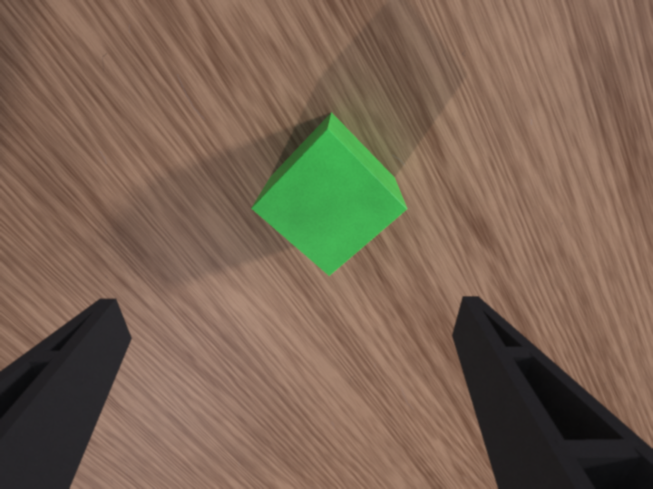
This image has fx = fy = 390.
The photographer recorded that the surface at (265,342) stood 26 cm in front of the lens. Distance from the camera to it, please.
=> 26 cm.
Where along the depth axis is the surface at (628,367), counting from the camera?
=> 25.6 cm.
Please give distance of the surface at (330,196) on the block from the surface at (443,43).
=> 9 cm.
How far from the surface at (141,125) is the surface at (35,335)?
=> 17.3 cm.
